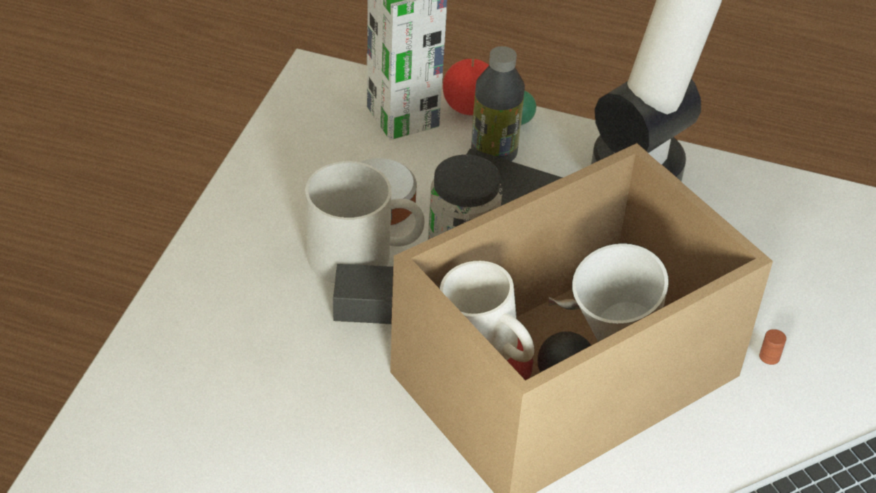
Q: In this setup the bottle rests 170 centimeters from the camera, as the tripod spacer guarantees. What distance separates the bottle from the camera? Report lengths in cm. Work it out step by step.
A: Distance from the camera = 170.0 cm (your figure)
There's nothing to calculate: the depth is 170.0 cm.
